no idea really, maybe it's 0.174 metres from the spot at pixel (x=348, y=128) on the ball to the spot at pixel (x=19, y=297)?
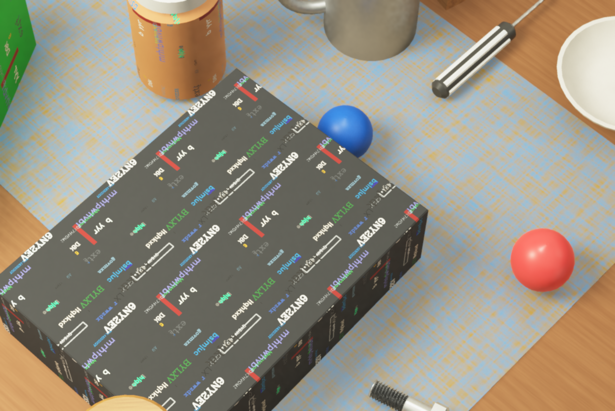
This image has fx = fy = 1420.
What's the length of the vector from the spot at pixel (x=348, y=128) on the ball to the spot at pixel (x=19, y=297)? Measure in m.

Looks like 0.239 metres.

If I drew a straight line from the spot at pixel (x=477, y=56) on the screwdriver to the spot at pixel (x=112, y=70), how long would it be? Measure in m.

My estimate is 0.253 metres.

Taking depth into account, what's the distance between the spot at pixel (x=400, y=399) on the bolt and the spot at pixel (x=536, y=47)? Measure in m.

It comes to 0.296 metres.

